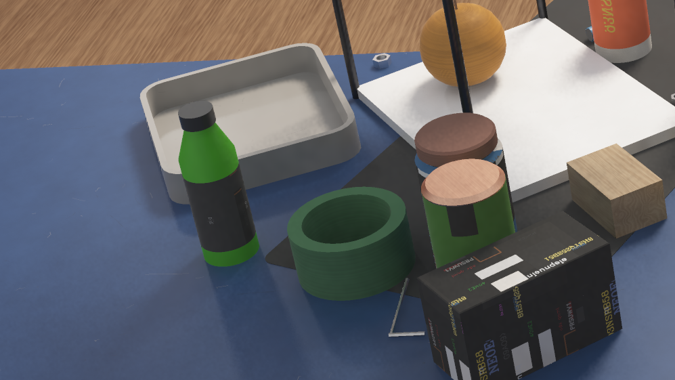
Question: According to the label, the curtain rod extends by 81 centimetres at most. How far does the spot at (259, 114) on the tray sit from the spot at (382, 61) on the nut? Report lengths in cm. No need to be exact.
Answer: 14 centimetres

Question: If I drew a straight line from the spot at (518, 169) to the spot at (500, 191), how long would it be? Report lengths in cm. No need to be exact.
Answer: 23 centimetres

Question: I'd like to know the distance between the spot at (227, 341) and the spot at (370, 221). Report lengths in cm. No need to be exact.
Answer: 17 centimetres

